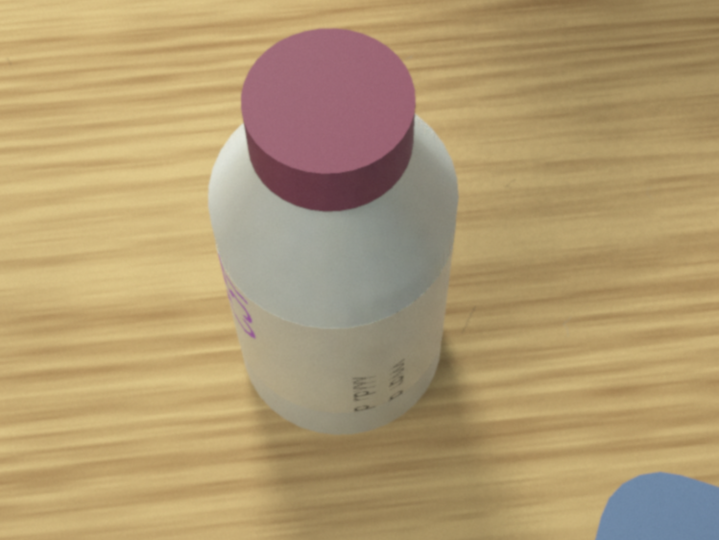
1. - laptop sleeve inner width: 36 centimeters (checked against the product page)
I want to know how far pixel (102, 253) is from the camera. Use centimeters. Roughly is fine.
It's about 32 centimeters away.
